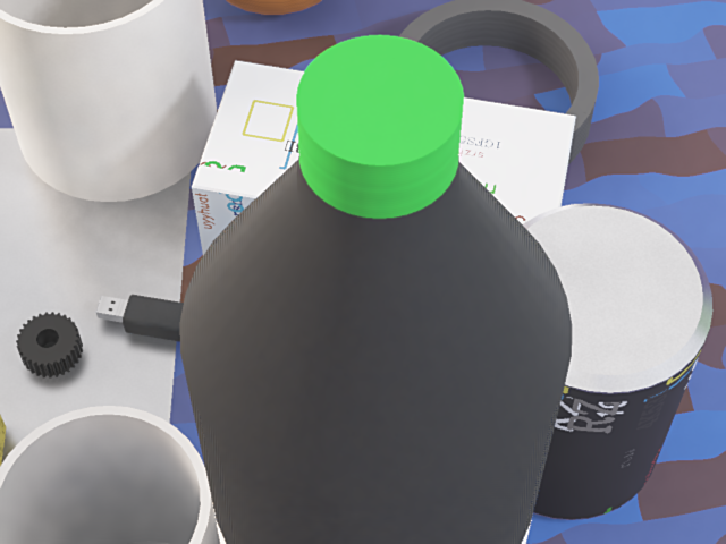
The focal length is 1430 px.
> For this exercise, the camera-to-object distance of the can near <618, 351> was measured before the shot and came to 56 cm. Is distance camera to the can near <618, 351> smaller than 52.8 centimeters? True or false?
false
